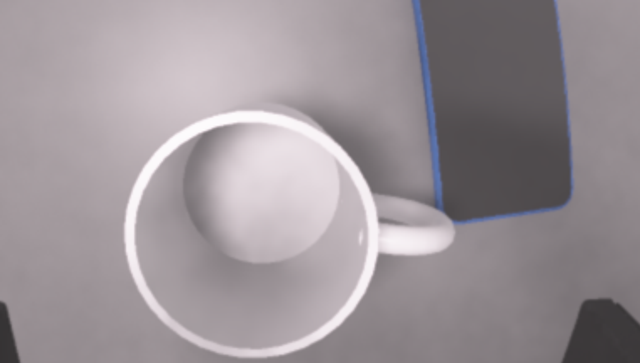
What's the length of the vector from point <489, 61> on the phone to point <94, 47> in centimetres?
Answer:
18.6 cm
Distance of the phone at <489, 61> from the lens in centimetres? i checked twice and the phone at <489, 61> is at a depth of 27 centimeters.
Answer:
27 cm
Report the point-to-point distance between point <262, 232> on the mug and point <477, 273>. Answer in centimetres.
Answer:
10.9 cm
